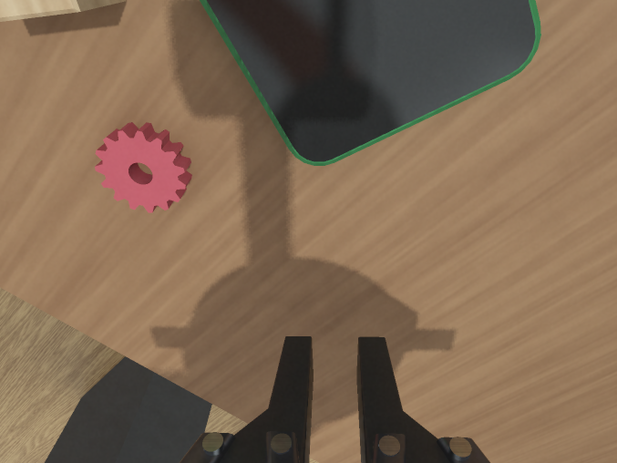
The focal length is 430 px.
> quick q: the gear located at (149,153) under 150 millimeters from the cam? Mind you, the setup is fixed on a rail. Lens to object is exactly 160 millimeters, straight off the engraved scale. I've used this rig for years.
no
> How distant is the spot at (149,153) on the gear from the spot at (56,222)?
65 millimeters
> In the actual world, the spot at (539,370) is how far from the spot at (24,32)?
277 millimeters
